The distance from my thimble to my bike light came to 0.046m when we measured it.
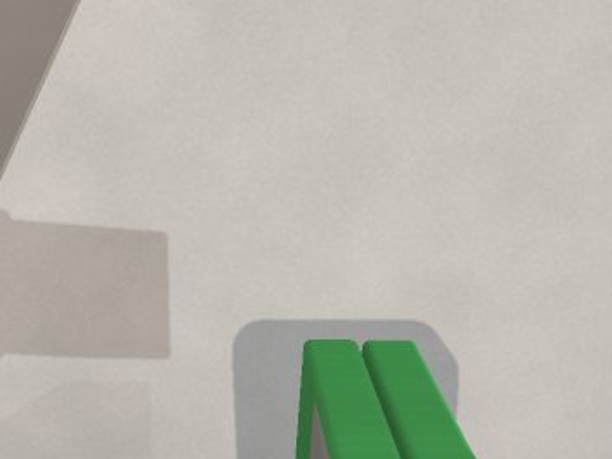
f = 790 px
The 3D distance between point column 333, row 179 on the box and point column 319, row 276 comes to 0.019m.
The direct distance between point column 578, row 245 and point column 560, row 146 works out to 0.02m.
